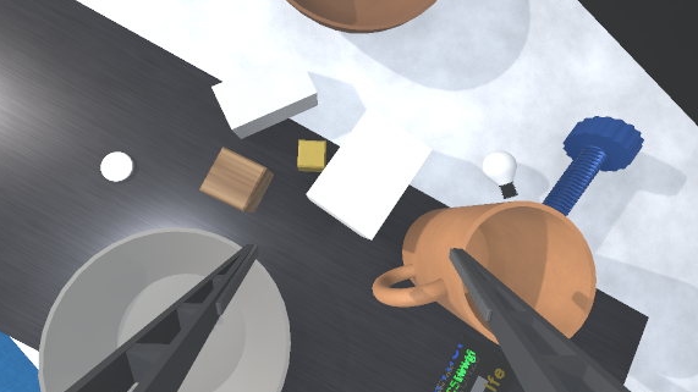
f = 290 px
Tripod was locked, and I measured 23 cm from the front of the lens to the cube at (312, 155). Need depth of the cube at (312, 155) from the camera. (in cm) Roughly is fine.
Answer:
23 cm
